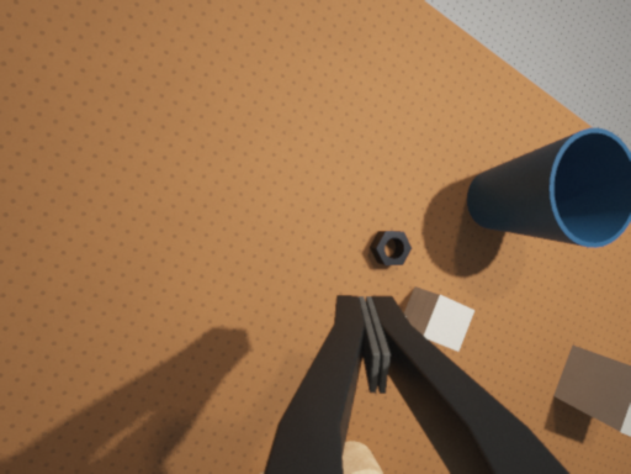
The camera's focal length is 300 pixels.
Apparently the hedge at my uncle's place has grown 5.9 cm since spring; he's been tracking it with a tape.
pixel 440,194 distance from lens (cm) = 24.9
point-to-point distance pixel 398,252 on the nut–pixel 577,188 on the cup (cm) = 13.7
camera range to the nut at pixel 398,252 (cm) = 23.4
